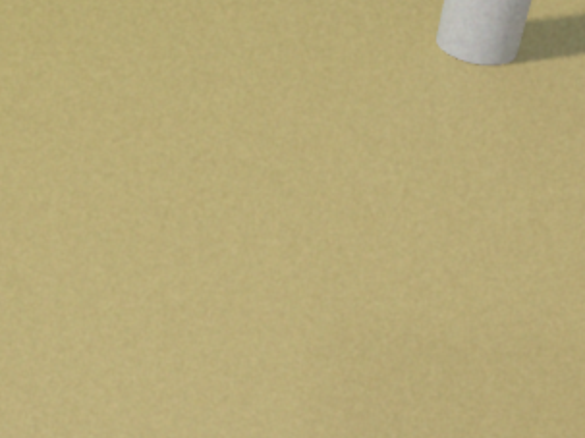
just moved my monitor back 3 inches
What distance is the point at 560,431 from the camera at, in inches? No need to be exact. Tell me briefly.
I'd estimate 6 inches.
